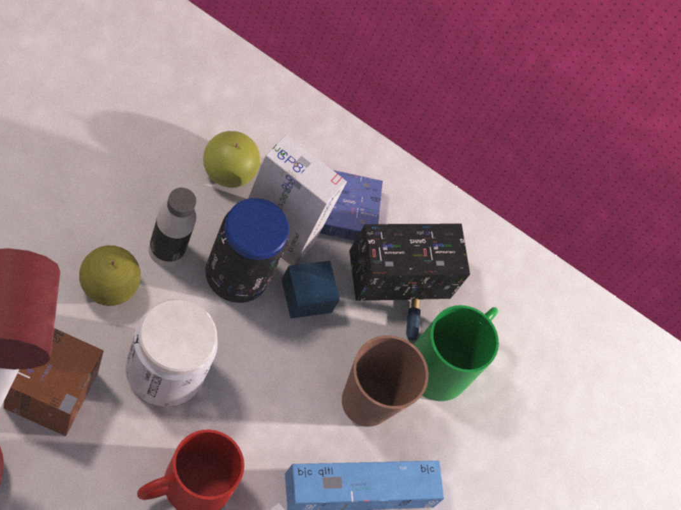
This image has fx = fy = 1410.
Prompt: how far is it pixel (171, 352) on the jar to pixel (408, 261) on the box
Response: About 0.31 metres

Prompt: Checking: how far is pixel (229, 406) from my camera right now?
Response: About 1.58 metres

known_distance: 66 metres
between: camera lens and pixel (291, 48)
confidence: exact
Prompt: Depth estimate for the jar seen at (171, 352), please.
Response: About 1.46 metres

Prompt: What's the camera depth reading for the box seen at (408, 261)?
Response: About 1.62 metres

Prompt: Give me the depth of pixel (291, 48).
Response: That 66 metres doesn't fit this picture. I'd estimate 2.05 metres.

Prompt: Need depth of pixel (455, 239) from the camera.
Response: About 1.64 metres

